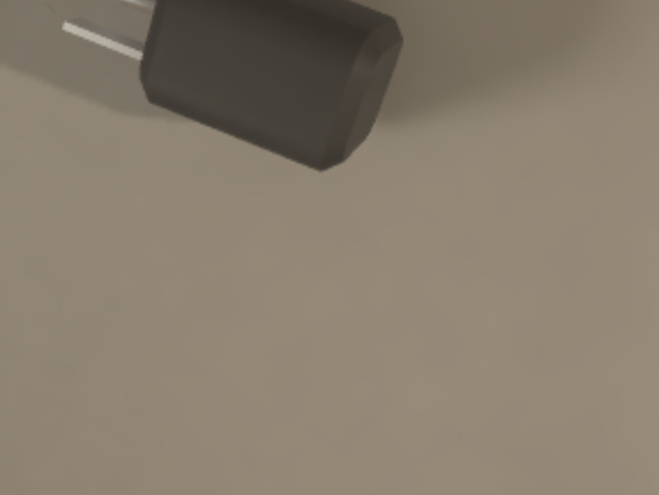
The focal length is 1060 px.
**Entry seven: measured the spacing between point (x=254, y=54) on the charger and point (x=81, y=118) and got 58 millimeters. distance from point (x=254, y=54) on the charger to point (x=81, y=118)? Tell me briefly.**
I get 58 millimeters.

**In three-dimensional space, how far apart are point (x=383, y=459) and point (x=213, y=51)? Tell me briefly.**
It comes to 94 millimeters.

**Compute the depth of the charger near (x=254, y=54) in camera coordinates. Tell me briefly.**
The camera is 161 millimeters from the charger near (x=254, y=54).

